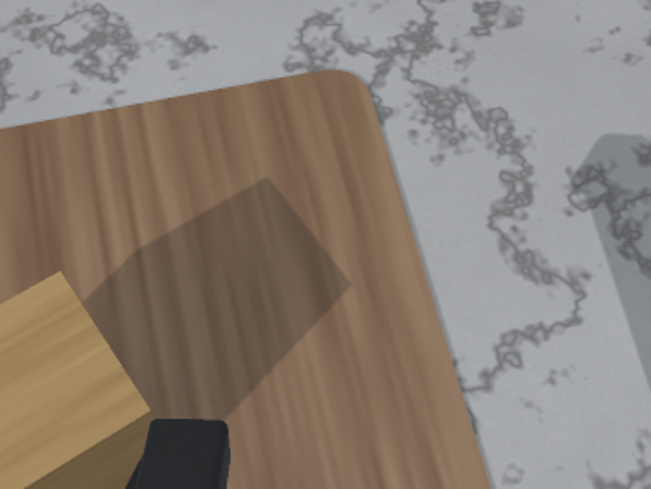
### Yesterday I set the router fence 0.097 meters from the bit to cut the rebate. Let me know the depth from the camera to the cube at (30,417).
0.175 meters

